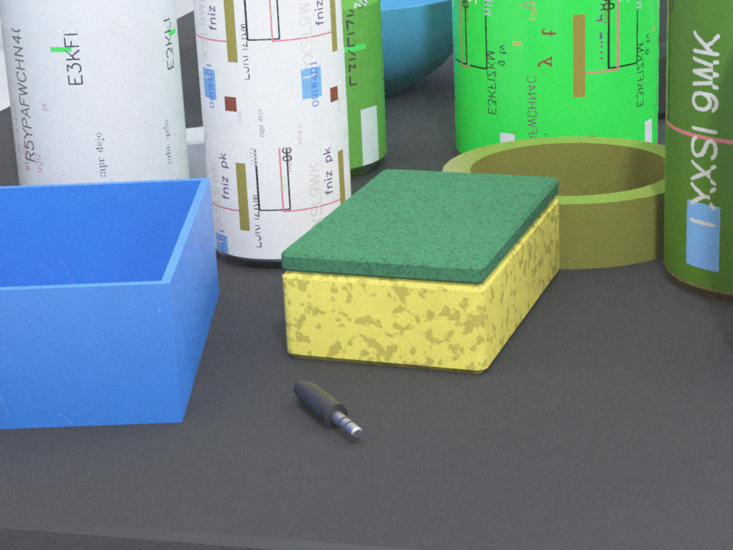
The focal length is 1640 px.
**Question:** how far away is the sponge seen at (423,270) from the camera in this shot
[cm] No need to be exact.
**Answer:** about 49 centimetres

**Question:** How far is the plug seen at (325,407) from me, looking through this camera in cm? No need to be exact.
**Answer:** about 46 centimetres

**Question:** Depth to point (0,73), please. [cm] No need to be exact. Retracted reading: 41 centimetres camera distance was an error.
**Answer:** about 464 centimetres

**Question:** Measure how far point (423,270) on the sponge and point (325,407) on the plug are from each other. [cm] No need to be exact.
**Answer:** about 6 centimetres

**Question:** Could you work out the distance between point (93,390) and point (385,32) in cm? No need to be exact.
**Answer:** about 38 centimetres

